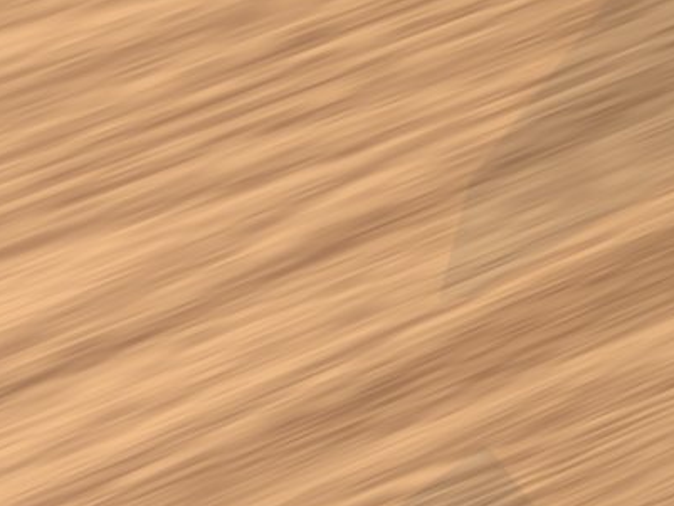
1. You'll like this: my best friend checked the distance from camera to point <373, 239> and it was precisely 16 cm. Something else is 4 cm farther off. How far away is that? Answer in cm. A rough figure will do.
That would be 20 cm.
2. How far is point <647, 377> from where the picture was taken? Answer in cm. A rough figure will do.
17 cm from the camera.
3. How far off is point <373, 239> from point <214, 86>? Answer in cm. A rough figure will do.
Straight line: 4 cm.
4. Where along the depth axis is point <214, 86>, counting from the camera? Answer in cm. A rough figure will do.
It's 15 cm away.
